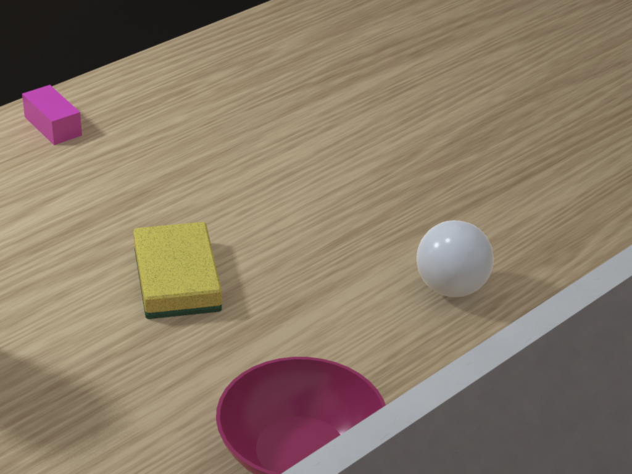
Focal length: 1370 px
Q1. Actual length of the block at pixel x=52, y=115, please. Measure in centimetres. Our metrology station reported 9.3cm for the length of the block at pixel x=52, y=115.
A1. 9.3

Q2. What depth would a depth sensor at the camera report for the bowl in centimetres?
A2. 141.6

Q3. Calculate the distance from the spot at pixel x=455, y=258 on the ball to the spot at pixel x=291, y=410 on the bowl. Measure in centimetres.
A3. 26.4

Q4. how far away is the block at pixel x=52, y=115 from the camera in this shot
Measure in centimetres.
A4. 180.1

